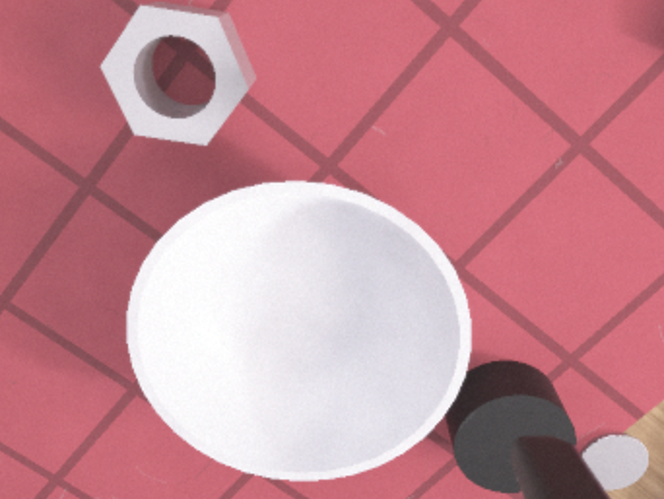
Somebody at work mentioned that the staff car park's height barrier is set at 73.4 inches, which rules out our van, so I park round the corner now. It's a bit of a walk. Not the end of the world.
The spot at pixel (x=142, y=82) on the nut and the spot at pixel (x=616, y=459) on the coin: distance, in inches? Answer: about 7.6 inches
